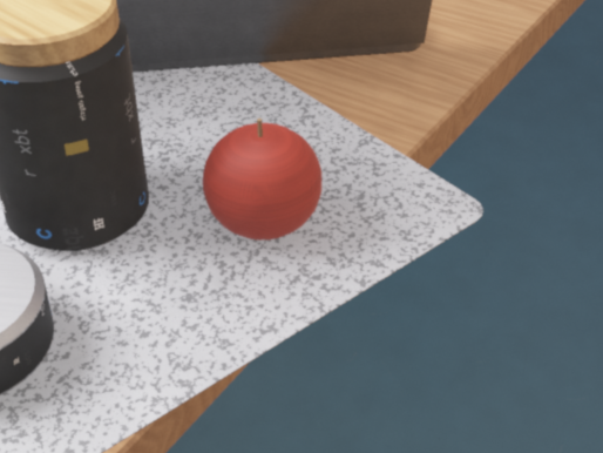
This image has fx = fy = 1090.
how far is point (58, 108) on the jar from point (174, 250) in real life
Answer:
approximately 104 millimeters
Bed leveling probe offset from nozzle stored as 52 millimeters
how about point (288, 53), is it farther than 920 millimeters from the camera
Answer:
nope
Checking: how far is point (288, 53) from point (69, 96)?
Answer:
approximately 235 millimeters
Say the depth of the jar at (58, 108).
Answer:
approximately 515 millimeters
